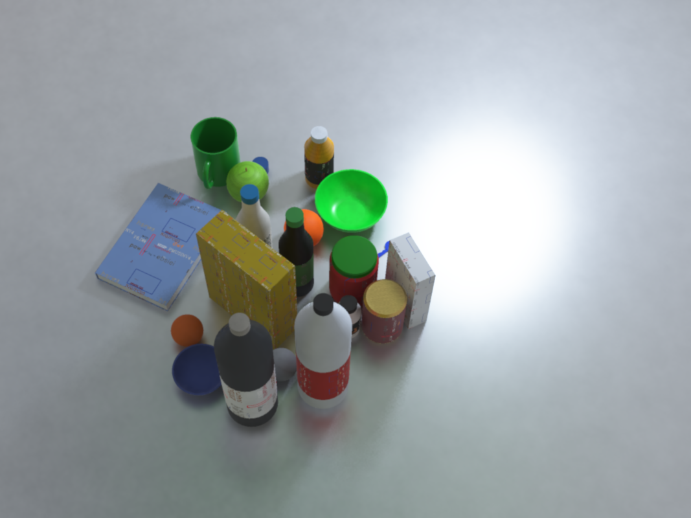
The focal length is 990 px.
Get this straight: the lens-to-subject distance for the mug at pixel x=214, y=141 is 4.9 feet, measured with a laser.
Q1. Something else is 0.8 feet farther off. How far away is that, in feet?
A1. 5.7

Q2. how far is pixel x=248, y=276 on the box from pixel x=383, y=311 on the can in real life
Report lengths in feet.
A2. 0.6

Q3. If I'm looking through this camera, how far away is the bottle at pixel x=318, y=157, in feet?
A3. 4.7

